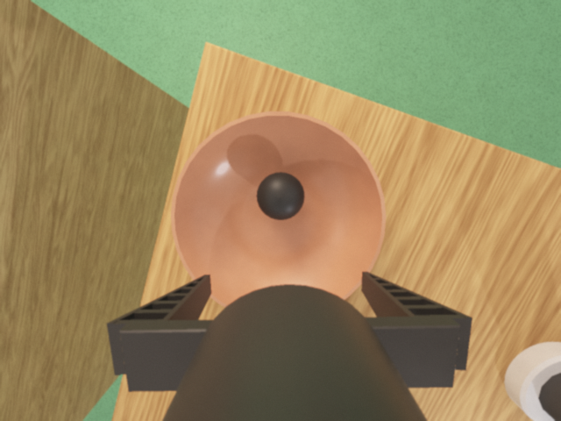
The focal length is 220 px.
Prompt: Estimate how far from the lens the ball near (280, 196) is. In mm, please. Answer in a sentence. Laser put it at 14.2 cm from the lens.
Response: Along the camera's viewing axis, the ball near (280, 196) is 142 mm out.

